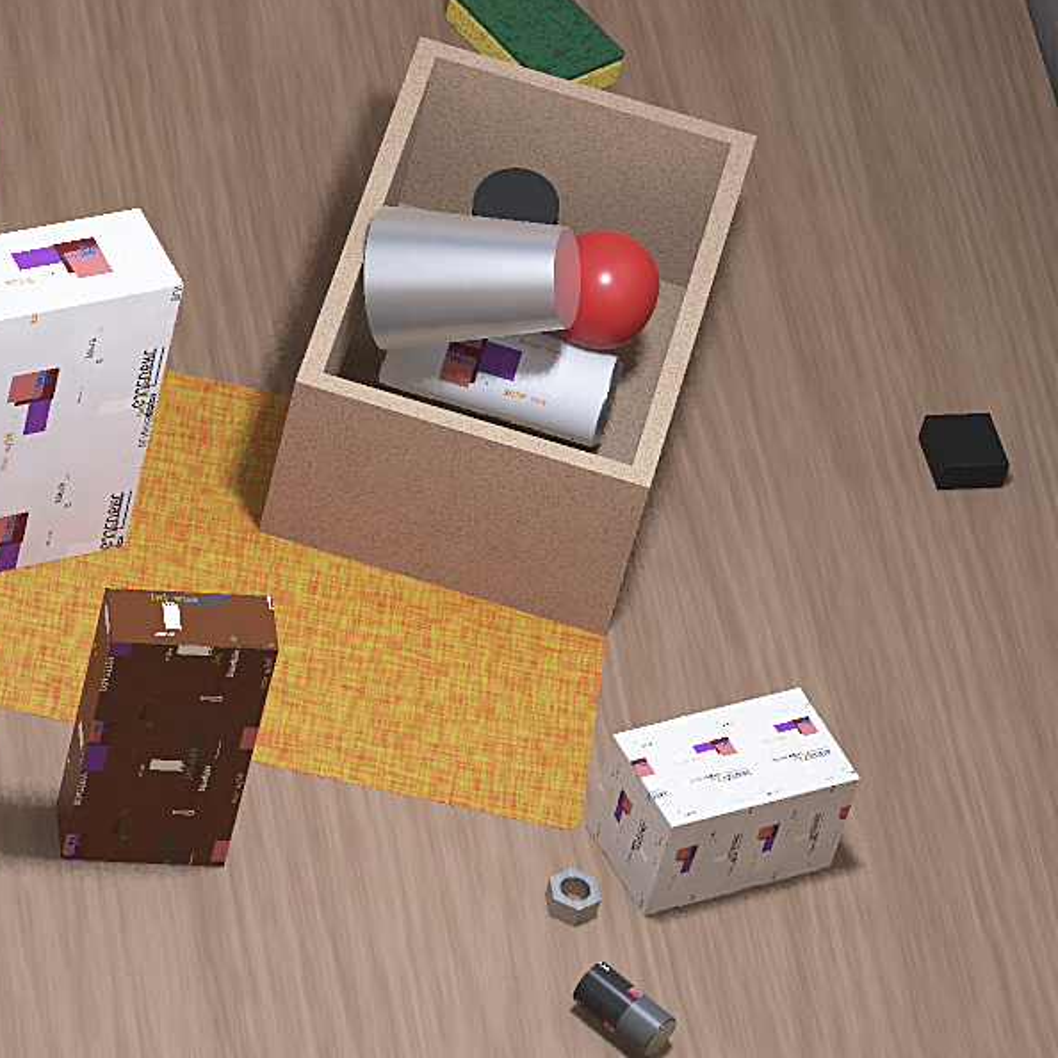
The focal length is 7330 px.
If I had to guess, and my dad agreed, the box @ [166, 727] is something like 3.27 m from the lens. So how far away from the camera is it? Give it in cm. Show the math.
True span: about 9.5 cm
Endpoints: (79, 708), (251, 747)
Apparent span = sqrt((251 - 79)^2 + (747 - 708)^2) = 176 px
Distance from the camera = focal length * true span / apparent span = 7330 * 9.5 / 176 = 395.7 cm
